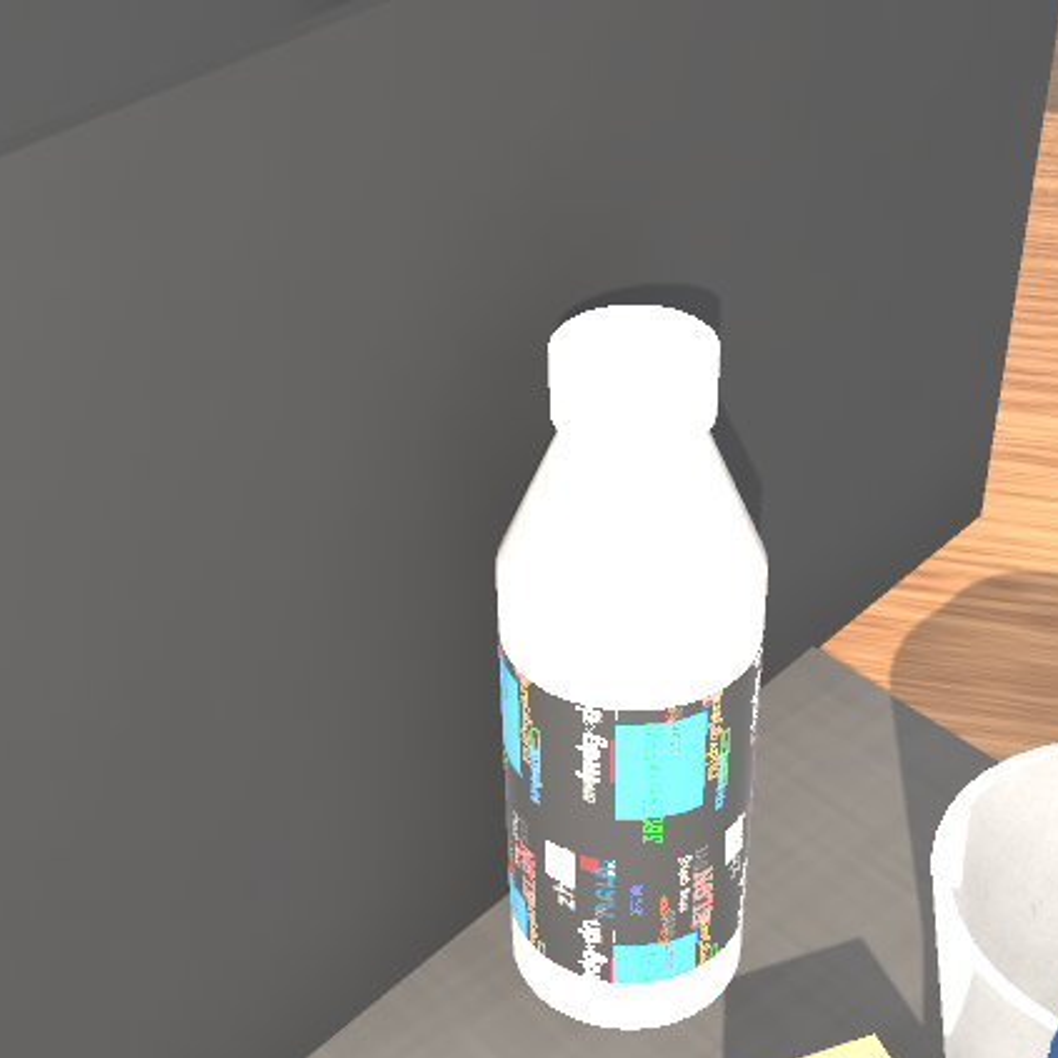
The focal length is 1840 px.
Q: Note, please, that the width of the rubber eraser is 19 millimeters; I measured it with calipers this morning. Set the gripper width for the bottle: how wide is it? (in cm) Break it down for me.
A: Distance ≈ 35.4 cm
Endpoints: (501, 666), (759, 666)
Apparent size = 759 - 501 = 258 px
Physical size = distance × apparent size / focal length = 35.4 × 258 / 1840 = 5.0 cm
